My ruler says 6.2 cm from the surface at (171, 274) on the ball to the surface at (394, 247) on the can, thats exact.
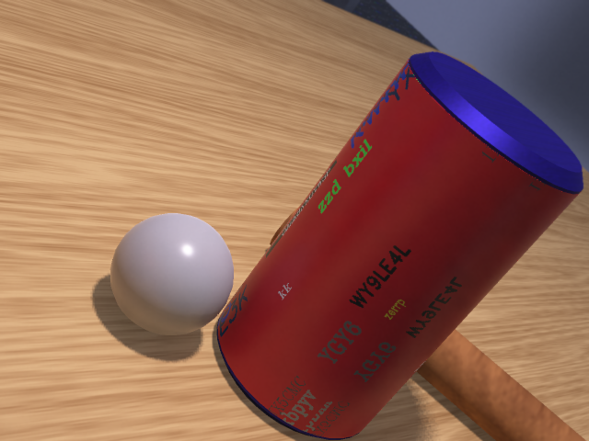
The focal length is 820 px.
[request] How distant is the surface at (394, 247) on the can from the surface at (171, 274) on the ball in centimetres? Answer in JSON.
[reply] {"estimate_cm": 6.2}
